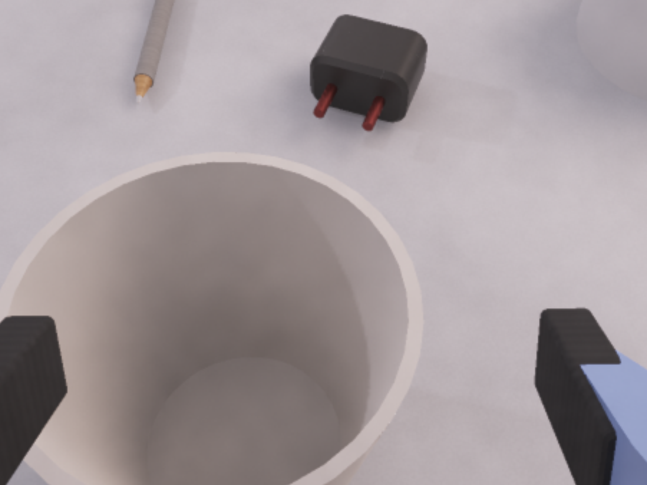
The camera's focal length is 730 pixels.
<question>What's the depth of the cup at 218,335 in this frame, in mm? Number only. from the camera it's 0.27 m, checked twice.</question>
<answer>270</answer>
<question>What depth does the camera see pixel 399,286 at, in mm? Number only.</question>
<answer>195</answer>
